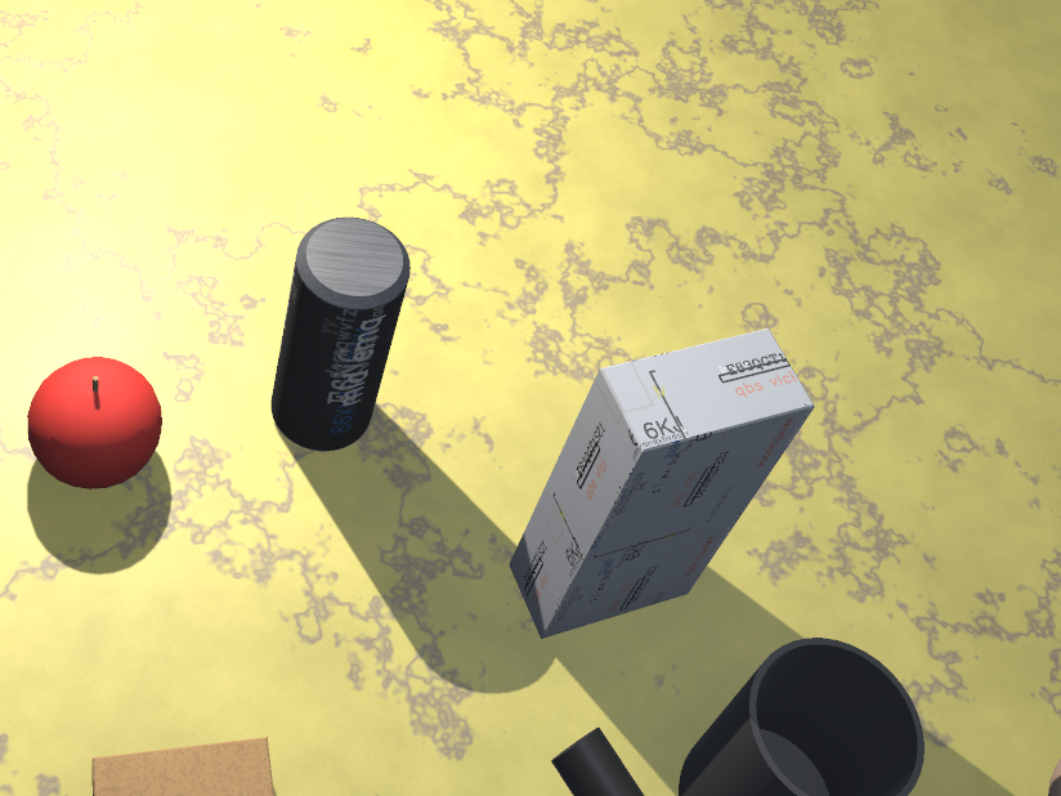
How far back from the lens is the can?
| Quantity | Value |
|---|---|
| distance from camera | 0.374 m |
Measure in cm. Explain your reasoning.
Depth = 37.4 cm (from the question)
There's nothing to calculate: the depth is 37.4 cm.
